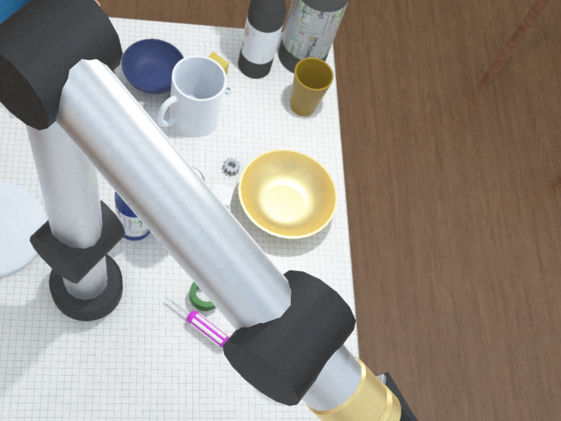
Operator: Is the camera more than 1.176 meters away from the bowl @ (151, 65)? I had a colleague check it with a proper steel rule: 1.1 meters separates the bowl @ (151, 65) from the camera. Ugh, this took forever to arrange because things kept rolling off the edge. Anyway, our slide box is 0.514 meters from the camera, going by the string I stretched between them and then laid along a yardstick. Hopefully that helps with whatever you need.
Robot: no
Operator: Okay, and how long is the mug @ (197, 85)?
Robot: 0.118 meters
